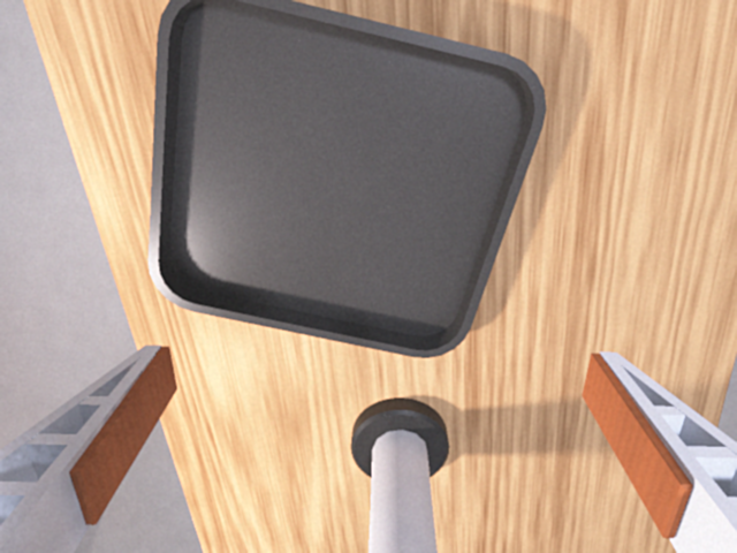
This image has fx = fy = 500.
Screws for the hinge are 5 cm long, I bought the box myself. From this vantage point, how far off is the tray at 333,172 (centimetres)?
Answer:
37 cm
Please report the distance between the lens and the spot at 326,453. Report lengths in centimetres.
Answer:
49 cm
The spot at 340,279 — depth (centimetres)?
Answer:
40 cm
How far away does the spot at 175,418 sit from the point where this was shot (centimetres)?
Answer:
47 cm
